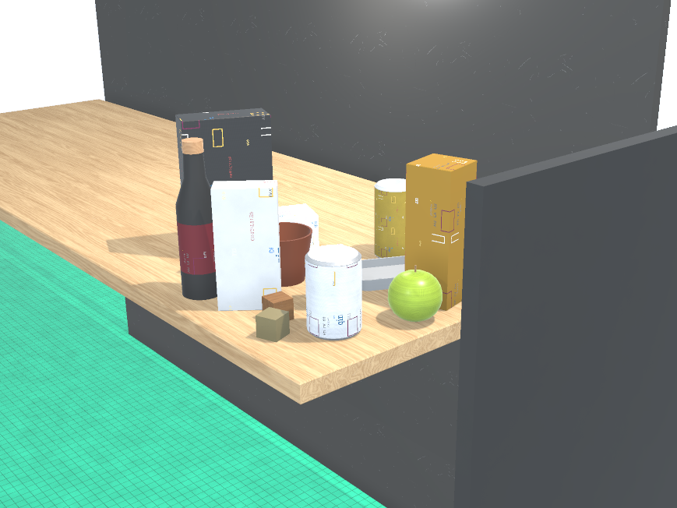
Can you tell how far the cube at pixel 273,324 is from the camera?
About 1206 mm from the camera.

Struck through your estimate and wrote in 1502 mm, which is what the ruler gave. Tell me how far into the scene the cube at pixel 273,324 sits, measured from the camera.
Based on your figure, 1502 mm.

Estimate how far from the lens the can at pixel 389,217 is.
It's 1819 mm away.

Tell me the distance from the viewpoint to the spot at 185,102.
3106 mm from the camera.

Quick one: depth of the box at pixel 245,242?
It's 1589 mm away.

